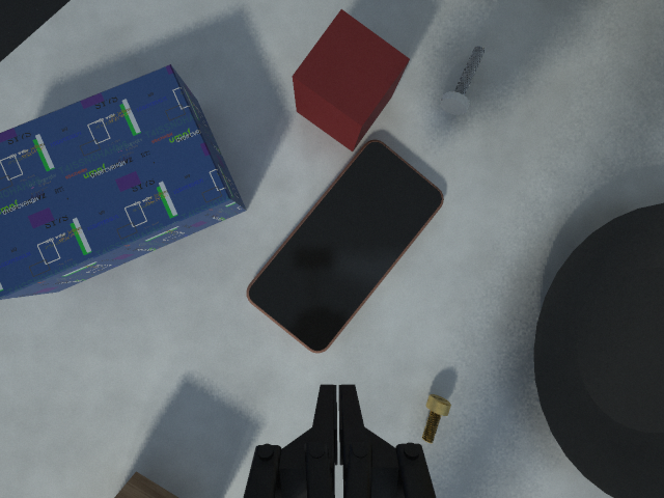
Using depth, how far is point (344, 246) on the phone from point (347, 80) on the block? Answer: ~10.2 centimeters
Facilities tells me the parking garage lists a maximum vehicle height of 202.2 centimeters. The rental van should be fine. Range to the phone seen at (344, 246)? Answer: ~23.8 centimeters
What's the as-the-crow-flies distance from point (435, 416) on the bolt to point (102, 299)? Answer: ~23.9 centimeters
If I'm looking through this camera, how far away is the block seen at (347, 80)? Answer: ~20 centimeters
